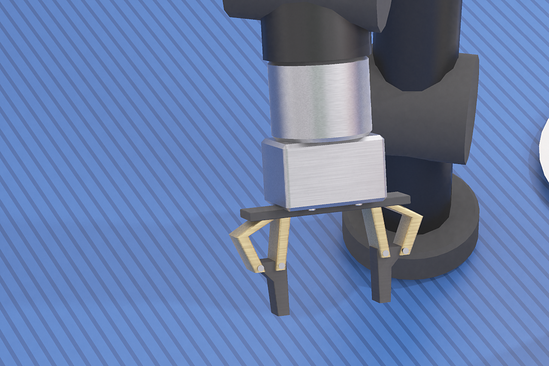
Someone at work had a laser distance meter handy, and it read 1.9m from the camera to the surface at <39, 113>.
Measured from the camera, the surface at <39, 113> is 1.9m away.
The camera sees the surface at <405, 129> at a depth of 1.6m.
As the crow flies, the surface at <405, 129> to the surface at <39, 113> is 0.4m.
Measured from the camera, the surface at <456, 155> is 1.6m away.
